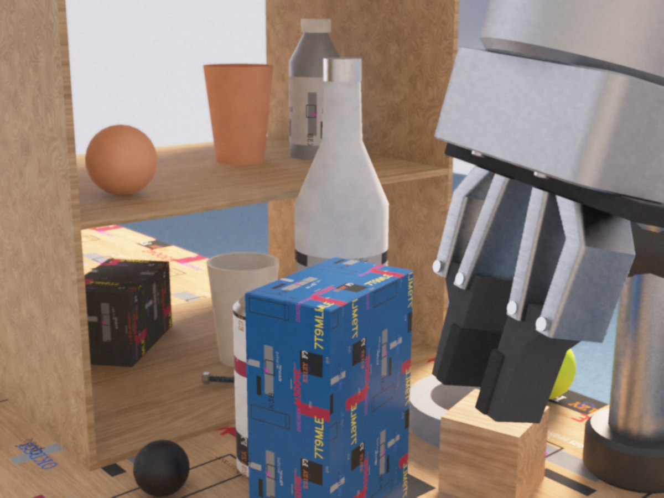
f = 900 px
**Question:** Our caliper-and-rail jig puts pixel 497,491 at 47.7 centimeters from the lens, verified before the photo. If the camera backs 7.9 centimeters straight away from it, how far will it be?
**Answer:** 55.6 centimeters.

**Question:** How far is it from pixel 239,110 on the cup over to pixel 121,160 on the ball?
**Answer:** Approximately 14.7 centimeters.

